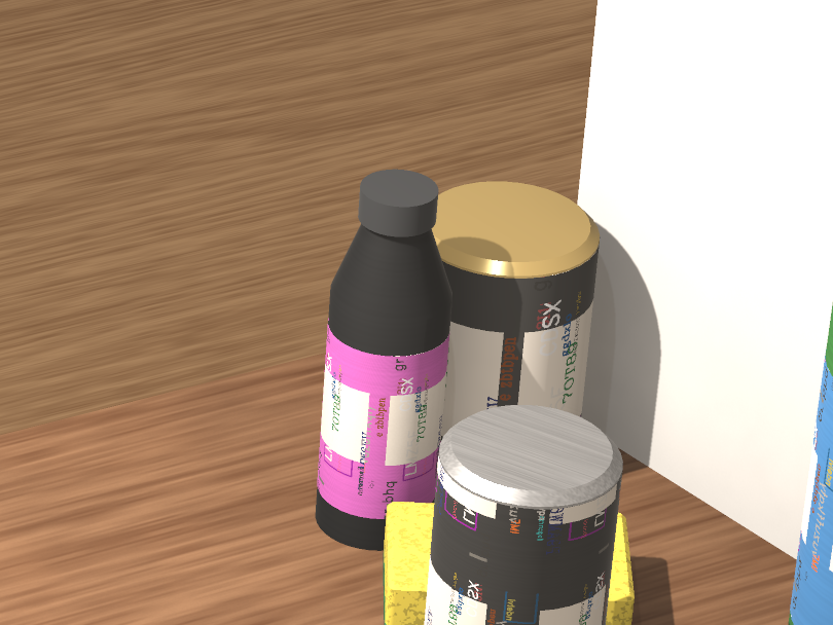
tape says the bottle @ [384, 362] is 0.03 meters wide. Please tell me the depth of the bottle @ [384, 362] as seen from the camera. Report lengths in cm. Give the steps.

True span = 3.0 cm (given)
Endpoints: (326, 355), (446, 364)
Span in the image = sqrt((446 - 326)^2 + (364 - 355)^2) = 120 px
Focal length: about 4230 px
Distance = focal length * true span / span in the image = 4230 * 3.0 / 120 = 105.8 cm
